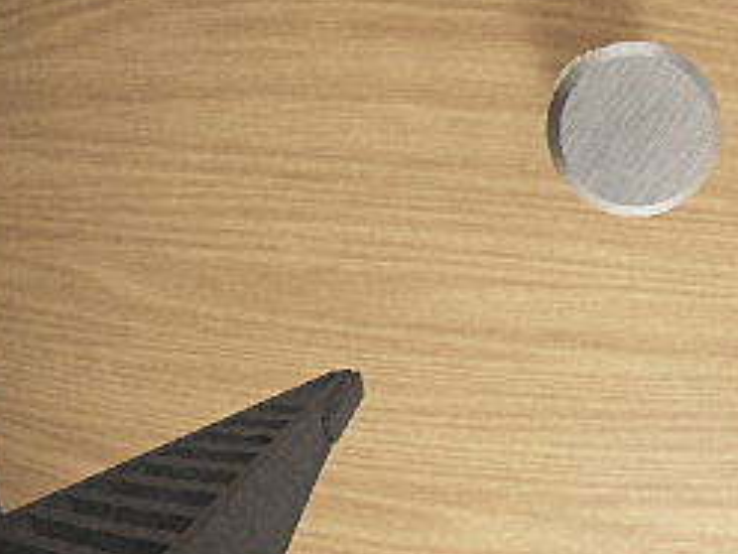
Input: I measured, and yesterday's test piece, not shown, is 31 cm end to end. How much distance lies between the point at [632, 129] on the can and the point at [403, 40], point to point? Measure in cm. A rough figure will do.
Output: 17 cm.
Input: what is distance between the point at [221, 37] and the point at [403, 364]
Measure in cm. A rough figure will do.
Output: 21 cm.
